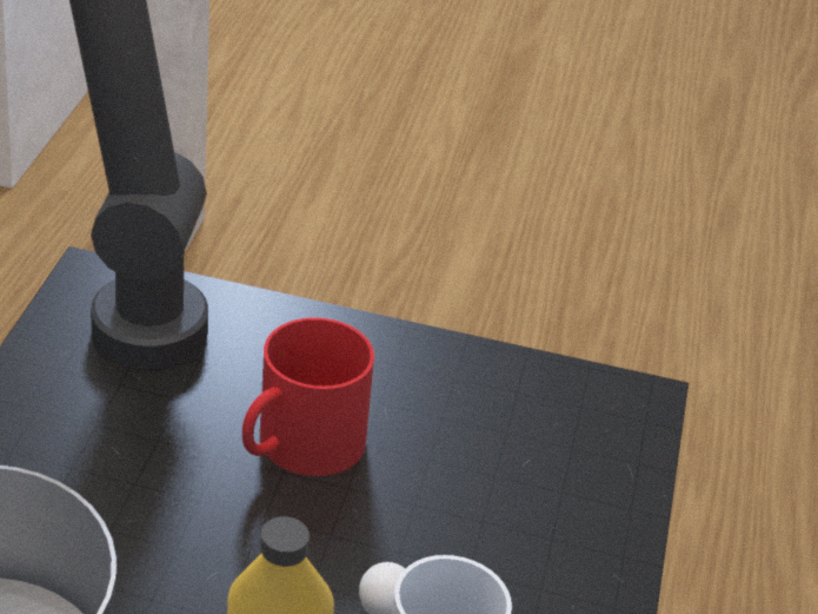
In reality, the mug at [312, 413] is 9 centimetres wide.
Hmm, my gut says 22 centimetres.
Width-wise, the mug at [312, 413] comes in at 9 centimetres.
